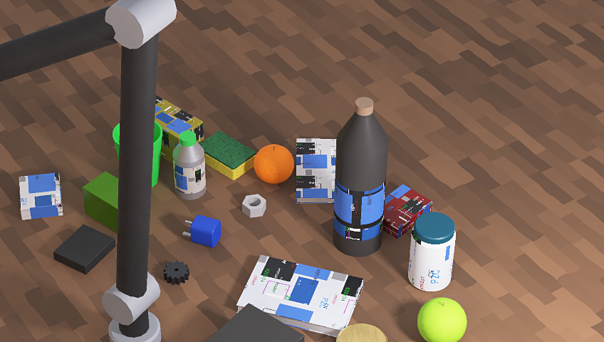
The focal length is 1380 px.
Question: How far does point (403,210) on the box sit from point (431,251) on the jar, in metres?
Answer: 0.2

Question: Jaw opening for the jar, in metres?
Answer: 0.07

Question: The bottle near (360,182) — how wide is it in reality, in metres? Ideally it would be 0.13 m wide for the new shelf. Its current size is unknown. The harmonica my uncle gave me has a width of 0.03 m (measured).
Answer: 0.09

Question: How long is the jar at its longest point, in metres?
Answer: 0.14

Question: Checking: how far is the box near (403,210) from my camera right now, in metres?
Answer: 2.49

